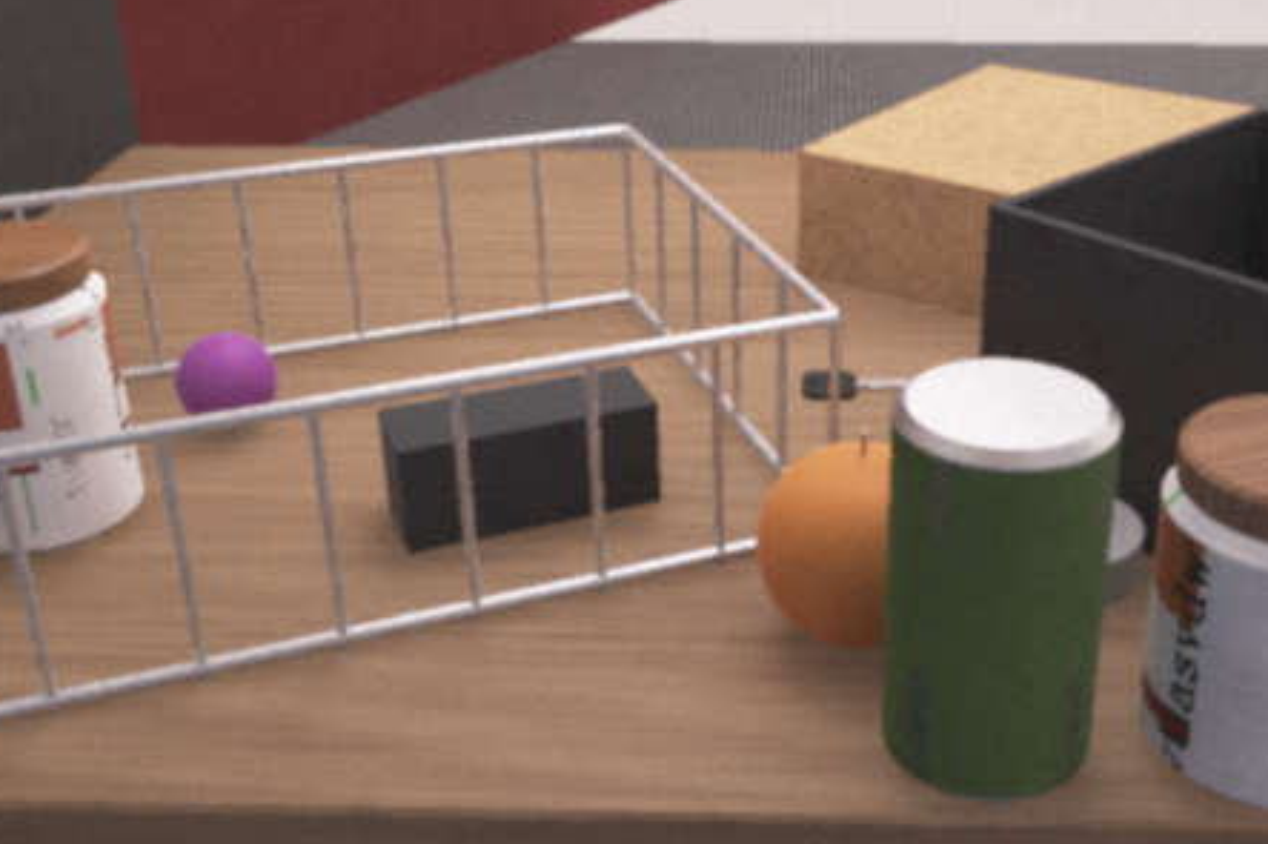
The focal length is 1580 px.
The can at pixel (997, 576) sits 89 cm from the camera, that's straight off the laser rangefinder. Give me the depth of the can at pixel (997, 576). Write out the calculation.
Depth = 89.0 cm (as stated)
There's nothing to calculate: the depth is 89.0 cm.
